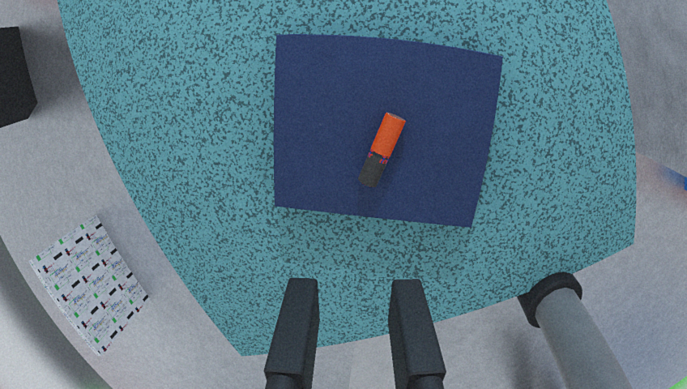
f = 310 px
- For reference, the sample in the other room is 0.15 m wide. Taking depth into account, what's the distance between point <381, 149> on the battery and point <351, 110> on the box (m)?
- Approximately 0.045 m.
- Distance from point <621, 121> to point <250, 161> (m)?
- Approximately 0.438 m.
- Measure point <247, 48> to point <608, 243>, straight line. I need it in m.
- Approximately 0.509 m.
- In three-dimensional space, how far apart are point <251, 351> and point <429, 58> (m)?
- Approximately 0.497 m.
